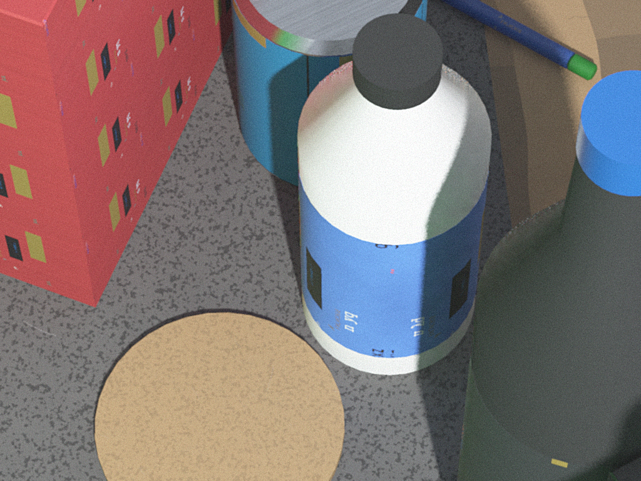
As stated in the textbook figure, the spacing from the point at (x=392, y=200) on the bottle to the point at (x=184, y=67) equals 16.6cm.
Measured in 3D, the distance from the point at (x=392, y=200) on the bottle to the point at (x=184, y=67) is 16.6cm.
